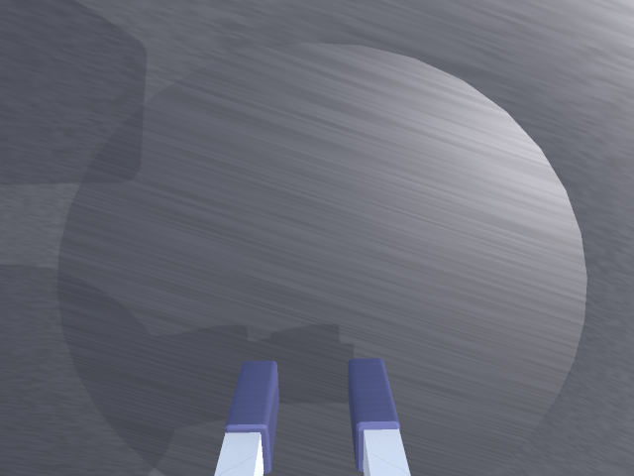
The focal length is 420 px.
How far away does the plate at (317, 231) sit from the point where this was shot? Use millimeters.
112
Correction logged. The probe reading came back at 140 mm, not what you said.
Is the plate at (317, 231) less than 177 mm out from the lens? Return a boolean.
true
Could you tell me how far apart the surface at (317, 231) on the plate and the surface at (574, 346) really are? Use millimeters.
100
